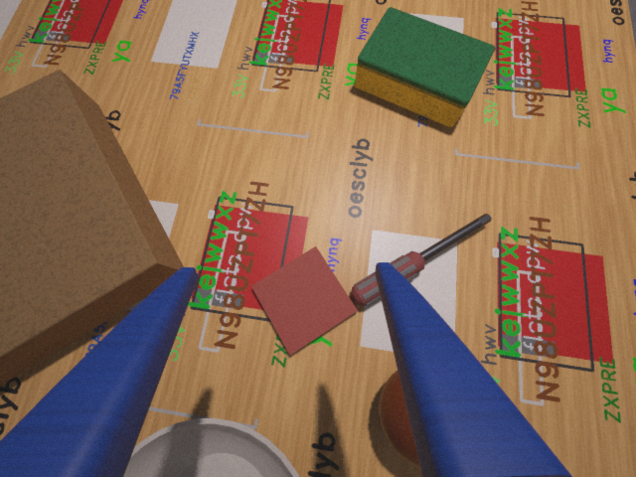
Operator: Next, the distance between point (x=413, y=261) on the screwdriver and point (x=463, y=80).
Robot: ~6 in
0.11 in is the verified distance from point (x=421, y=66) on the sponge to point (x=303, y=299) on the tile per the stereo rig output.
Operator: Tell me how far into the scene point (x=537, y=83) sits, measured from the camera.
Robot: 10.7 in or so.
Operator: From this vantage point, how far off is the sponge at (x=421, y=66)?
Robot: Roughly 9.4 in.
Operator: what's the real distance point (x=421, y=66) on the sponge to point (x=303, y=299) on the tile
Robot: I think there's been a mix-up: it looks like 8.4 in, not 0.11 in.
